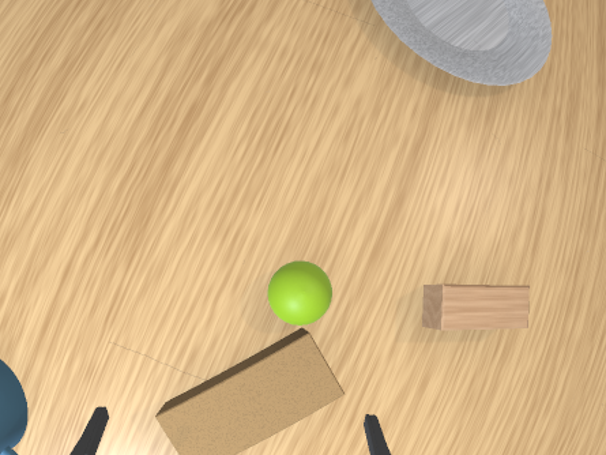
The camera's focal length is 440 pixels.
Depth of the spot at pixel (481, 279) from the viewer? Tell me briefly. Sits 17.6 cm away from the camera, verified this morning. 17.6 cm, going by the figure you gave.
